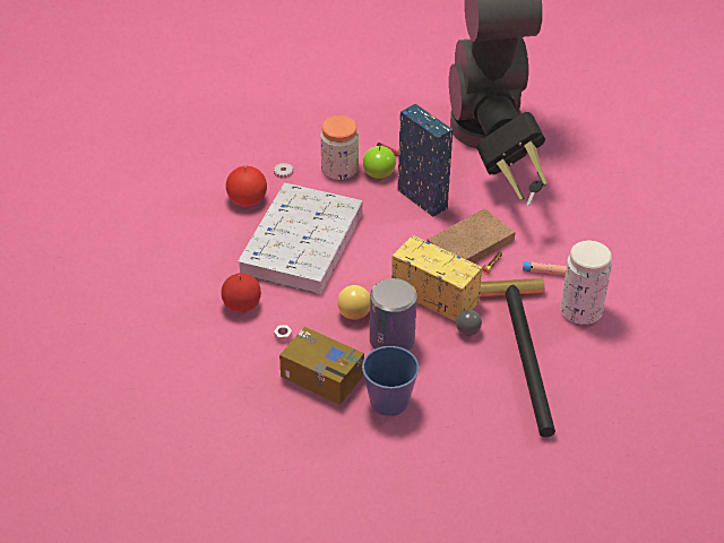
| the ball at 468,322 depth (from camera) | 7 feet |
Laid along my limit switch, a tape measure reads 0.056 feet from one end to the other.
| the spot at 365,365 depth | 6.7 feet |
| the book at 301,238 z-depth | 7.5 feet |
